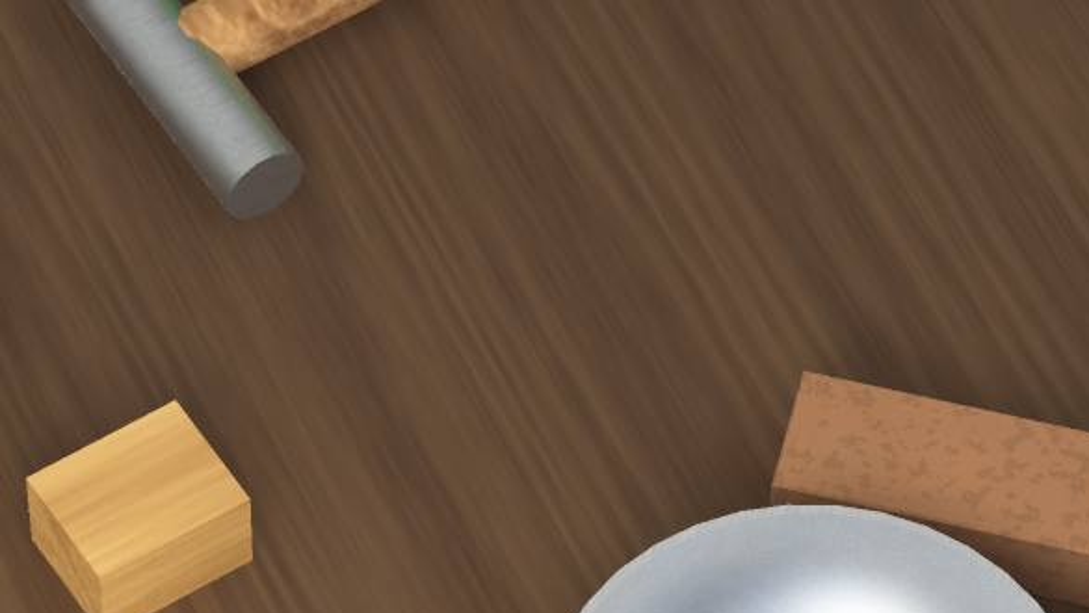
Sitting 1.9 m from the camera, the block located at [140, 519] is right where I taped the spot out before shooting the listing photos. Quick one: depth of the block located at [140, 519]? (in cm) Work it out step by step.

Depth ≈ 190.0 cm (from the question)
So the depth is 190.0 cm.
